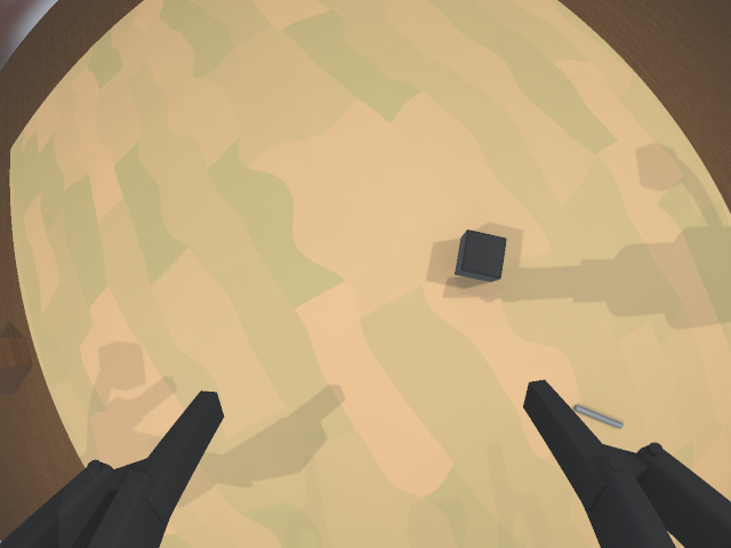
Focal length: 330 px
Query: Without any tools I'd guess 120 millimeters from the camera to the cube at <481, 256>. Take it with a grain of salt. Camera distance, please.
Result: Approx. 190 millimeters
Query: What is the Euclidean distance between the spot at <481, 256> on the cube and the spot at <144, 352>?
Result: Approx. 271 millimeters
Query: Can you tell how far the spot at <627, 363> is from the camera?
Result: Approx. 194 millimeters
